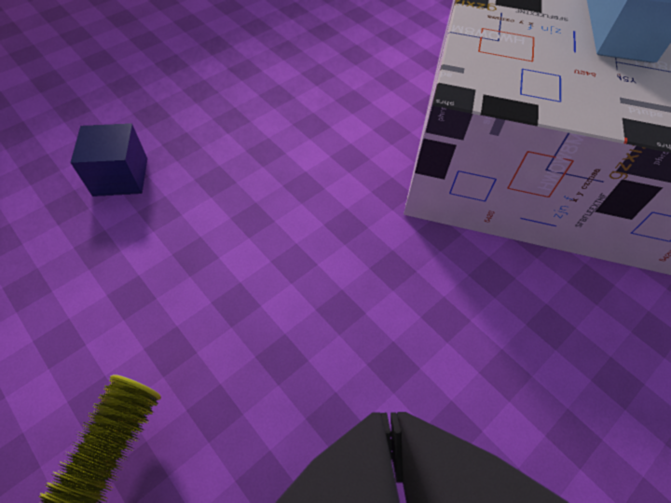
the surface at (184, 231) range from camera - 0.23 metres
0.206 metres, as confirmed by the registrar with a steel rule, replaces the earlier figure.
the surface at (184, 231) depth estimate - 0.206 metres
